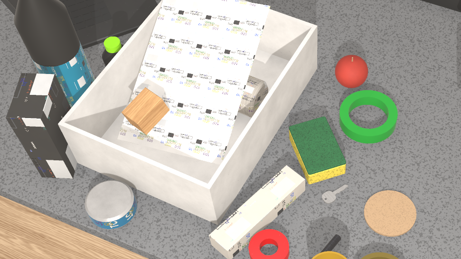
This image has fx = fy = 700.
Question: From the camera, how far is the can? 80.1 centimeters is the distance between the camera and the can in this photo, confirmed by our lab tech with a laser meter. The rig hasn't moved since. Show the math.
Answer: Depth = 80.1 cm (from the question)
So the depth is 80.1 cm.
